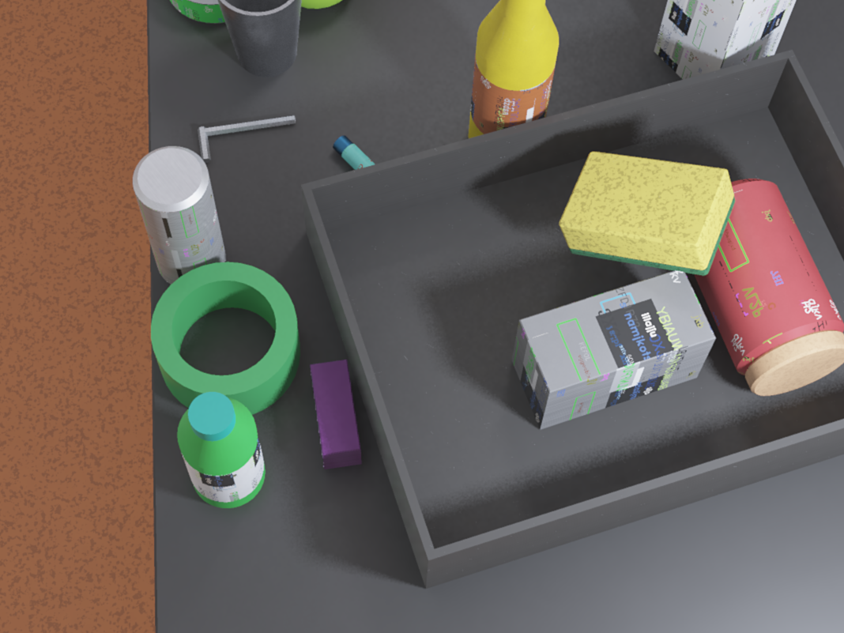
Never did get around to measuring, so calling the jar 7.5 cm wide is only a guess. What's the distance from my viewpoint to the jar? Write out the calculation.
Real size ≈ 8.3 cm
Endpoints: (710, 311), (813, 261)
Size in the image = √((813 − 710)² + (311 − 261)²) = 114 px
Focal length ≈ 1550 px
Depth = focal length × real size / size in the image = 1550 × 8.3 / 114 = 112.9 cm
